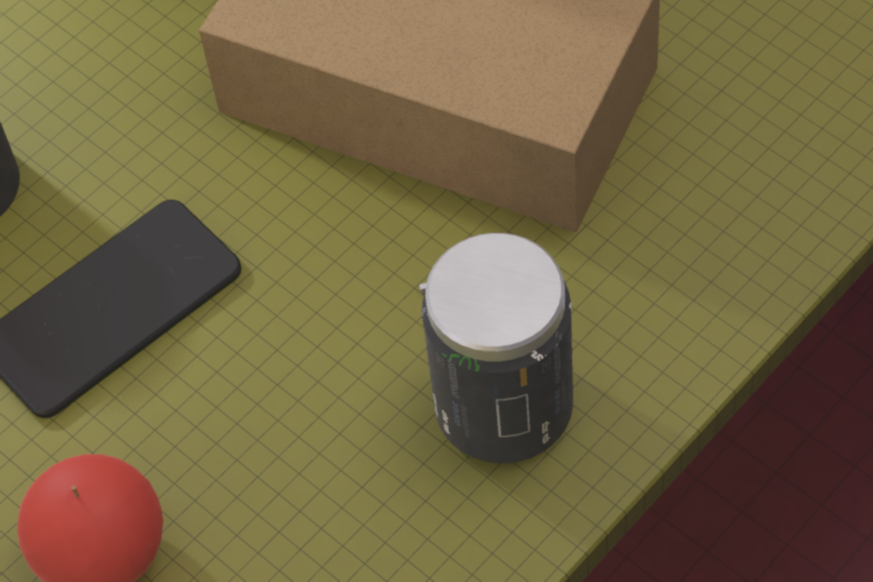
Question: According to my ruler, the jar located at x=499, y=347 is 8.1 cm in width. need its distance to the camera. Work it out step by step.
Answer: Real span = 8.1 cm (from the question)
Edges: (427, 357), (571, 338)
Span in pixels = sqrt((571 - 427)**2 + (357 - 338)**2) = 145 px
Focal length ~ 2160 px
Distance from the camera = focal length * real span / span in pixels = 2160 * 8.1 / 145 = 120.7 cm
